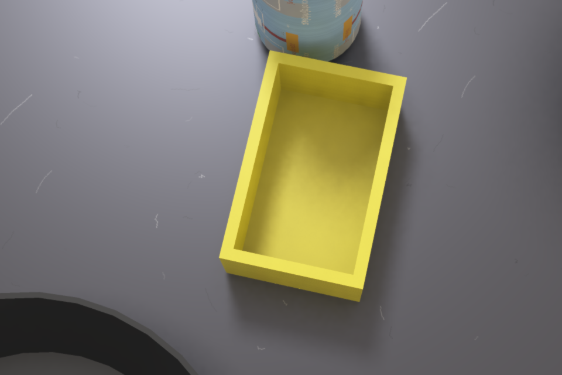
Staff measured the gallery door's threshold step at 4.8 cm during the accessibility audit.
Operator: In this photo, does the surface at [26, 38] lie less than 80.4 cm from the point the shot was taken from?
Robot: yep
